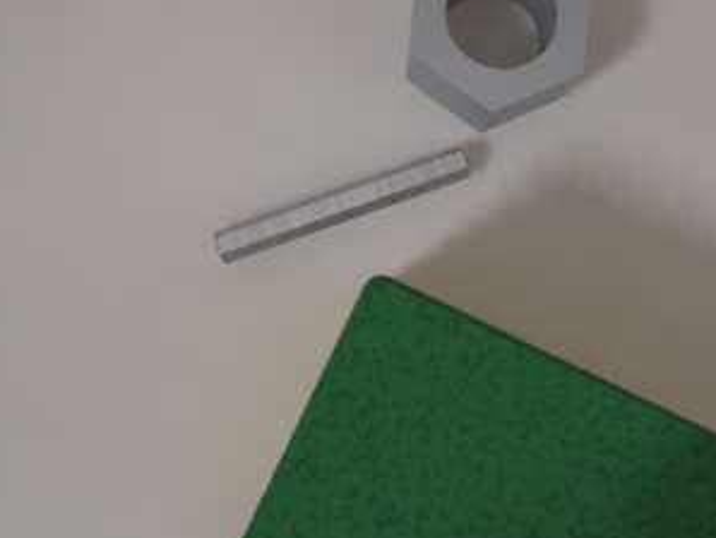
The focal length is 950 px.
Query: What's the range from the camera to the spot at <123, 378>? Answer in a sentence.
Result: The distance between the lens and the spot at <123, 378> is 7 inches.
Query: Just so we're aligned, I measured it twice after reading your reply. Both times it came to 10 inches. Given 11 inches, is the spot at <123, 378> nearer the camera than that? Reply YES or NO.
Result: YES.
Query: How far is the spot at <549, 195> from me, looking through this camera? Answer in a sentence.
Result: Relative to the camera, the spot at <549, 195> sits at a depth of 10 inches.
